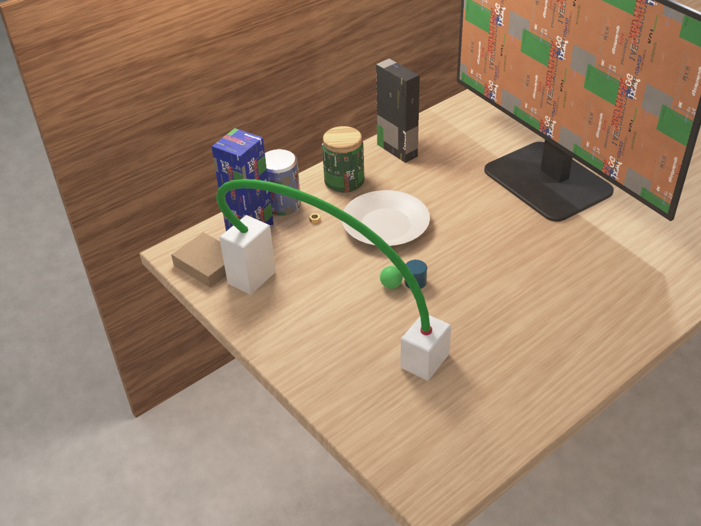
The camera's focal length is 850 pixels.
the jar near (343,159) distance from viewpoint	1.63 m
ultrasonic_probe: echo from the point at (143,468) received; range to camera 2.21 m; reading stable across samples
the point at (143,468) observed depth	2.21 m
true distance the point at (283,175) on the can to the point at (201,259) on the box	0.22 m
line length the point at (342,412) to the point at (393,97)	0.7 m
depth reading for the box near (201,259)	1.53 m
